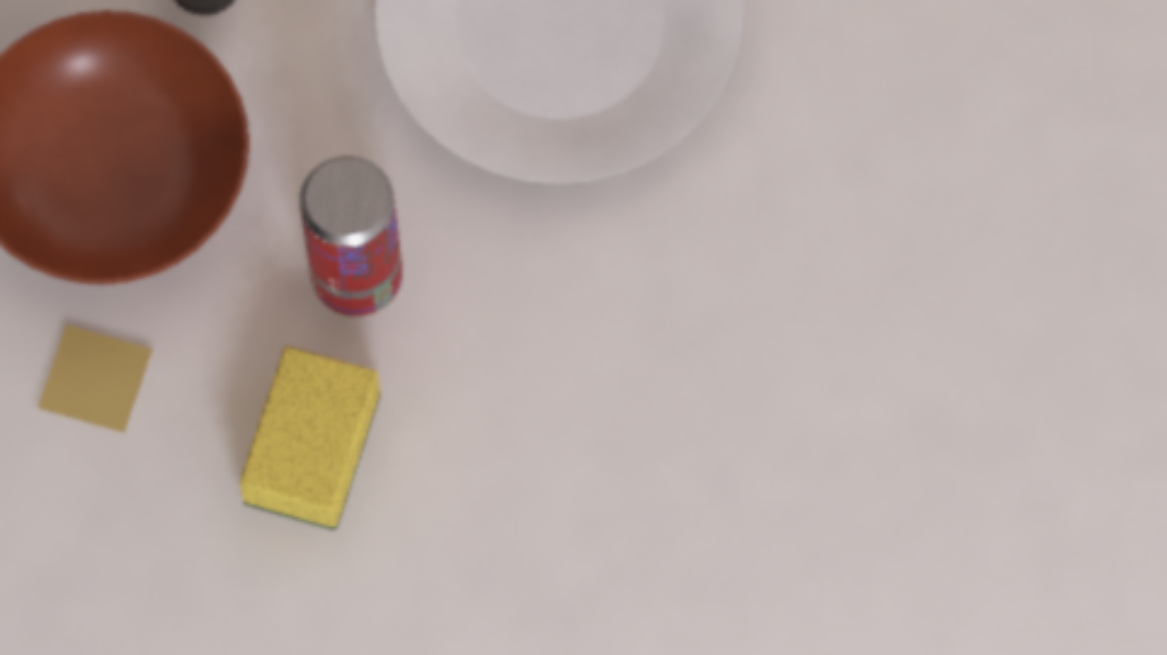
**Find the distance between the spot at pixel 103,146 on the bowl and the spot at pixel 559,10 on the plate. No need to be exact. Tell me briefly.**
Estimated: 0.3 m.

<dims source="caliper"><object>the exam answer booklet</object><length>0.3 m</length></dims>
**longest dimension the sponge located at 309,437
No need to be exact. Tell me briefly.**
around 0.1 m

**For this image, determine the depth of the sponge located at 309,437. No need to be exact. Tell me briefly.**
It's roughly 3.7 m from the lens.

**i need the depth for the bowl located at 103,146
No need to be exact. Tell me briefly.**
3.8 m from the camera.

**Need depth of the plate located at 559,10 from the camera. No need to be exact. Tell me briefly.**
About 3.8 m from the camera.

